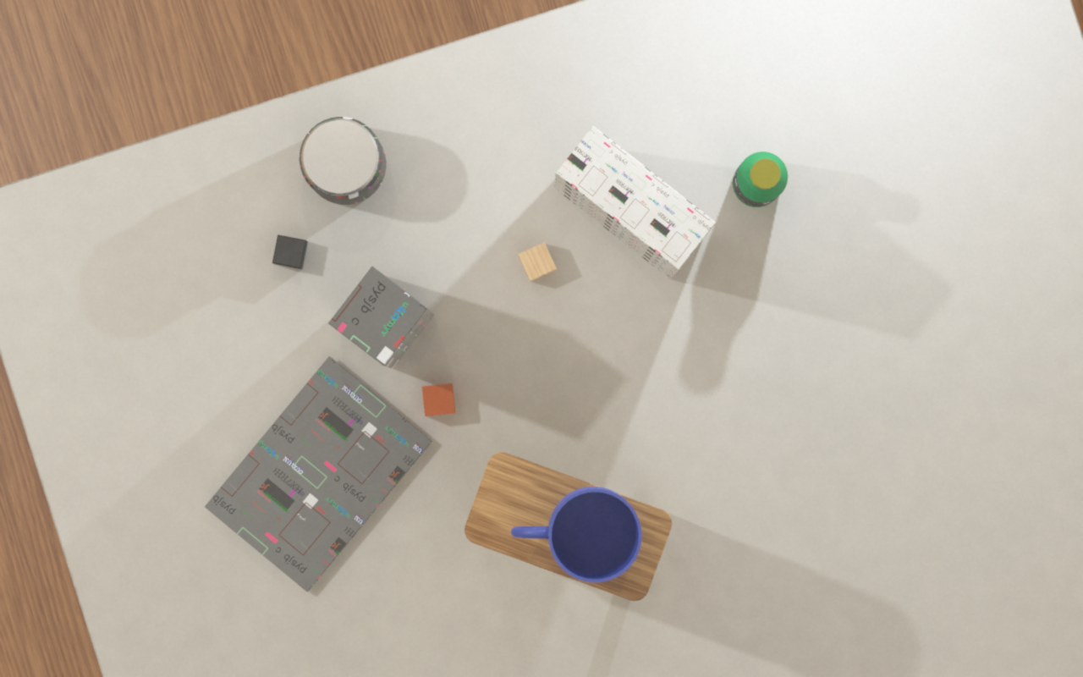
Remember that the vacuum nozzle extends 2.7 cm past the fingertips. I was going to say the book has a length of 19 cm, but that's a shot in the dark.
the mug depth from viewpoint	339 cm.
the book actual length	20 cm.
